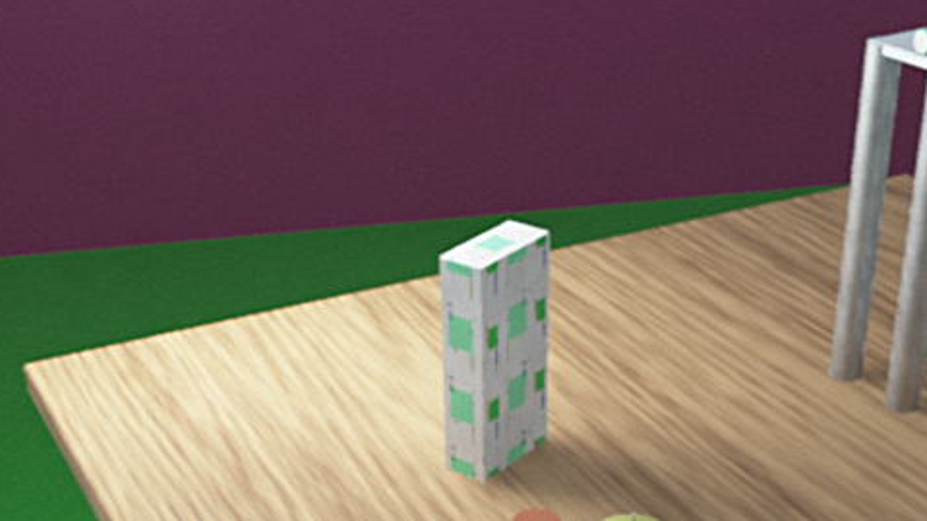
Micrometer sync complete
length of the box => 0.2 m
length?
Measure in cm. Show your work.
Real size ≈ 20.0 cm (your figure)
Answer: 20.0 cm
